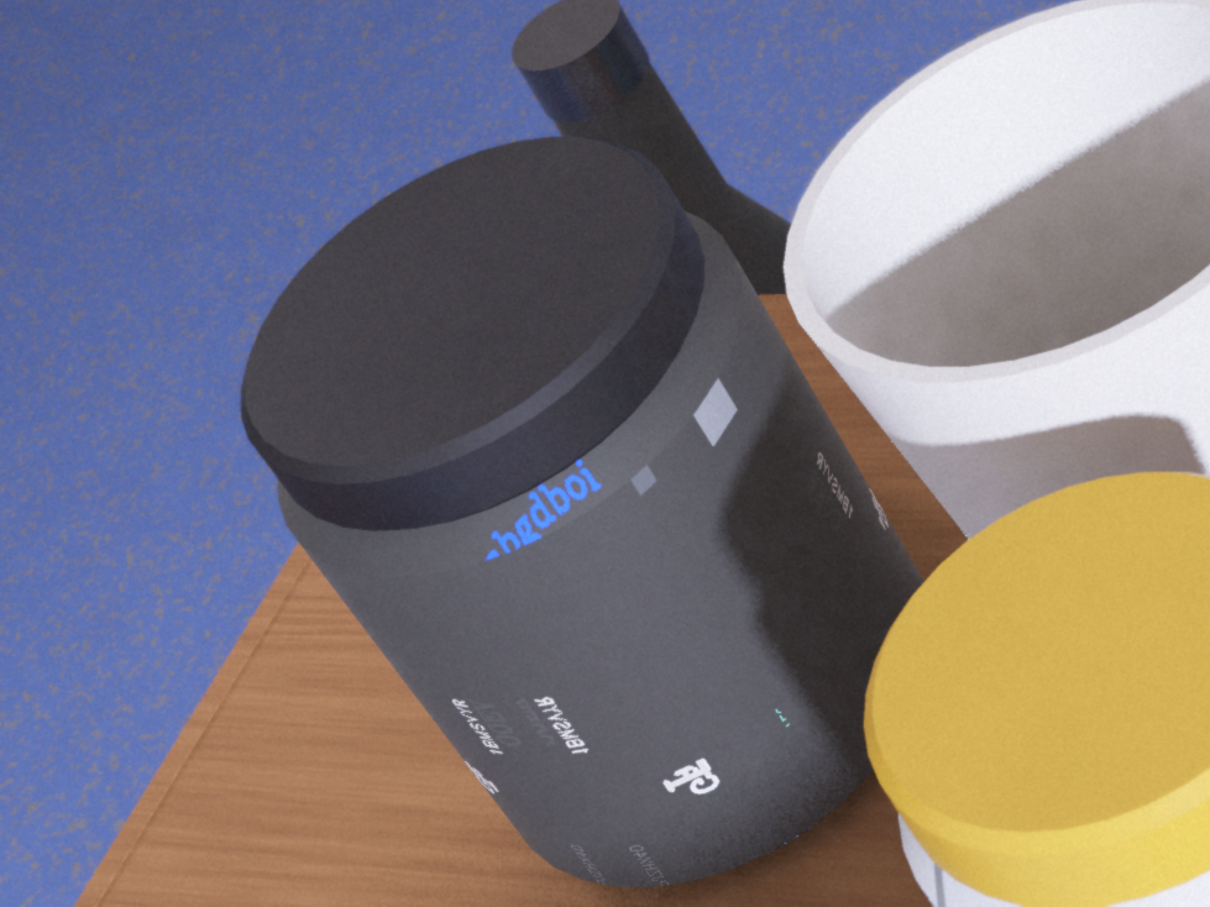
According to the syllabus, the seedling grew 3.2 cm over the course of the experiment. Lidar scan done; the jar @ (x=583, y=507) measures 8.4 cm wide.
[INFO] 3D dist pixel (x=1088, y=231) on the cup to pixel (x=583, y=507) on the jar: 9.6 cm
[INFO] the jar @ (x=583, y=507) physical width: 8.4 cm
